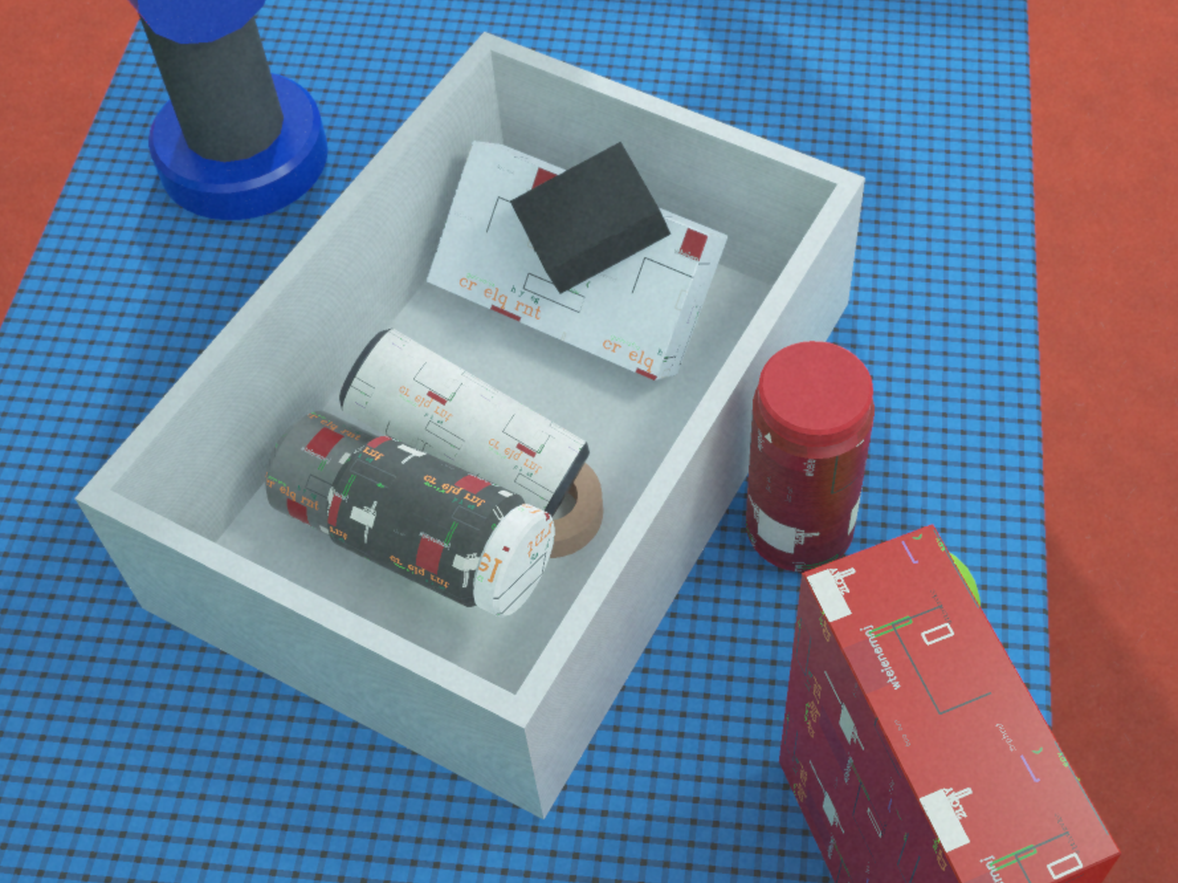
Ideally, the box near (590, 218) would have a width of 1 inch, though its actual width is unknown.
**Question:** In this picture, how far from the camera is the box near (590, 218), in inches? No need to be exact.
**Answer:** 36

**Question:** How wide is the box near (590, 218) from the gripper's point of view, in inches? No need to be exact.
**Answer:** 3

